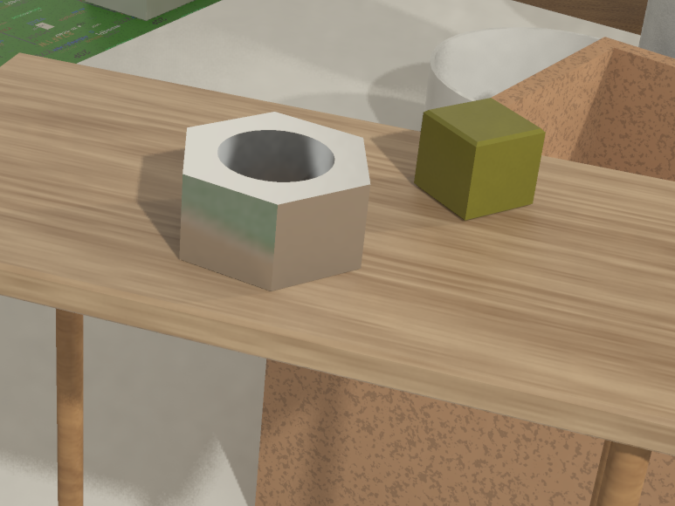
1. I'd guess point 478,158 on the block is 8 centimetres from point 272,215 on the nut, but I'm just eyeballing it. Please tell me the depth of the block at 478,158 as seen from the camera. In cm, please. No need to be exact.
32 centimetres
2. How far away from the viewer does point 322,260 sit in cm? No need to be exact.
30 centimetres
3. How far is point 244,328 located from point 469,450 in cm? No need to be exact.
32 centimetres
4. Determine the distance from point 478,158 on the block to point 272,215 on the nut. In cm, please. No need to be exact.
6 centimetres
